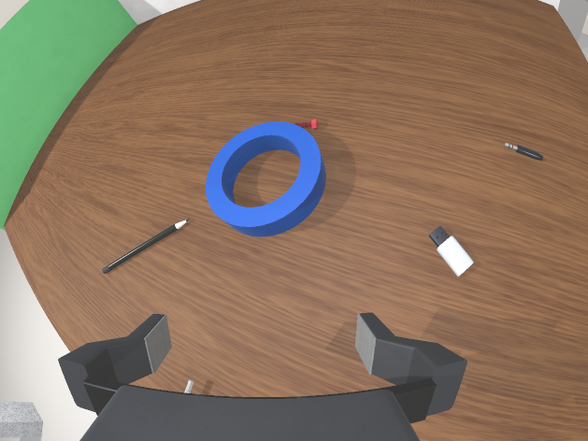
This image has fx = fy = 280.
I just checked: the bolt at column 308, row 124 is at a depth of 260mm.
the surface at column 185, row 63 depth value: 416mm
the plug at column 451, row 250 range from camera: 175mm
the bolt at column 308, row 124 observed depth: 260mm
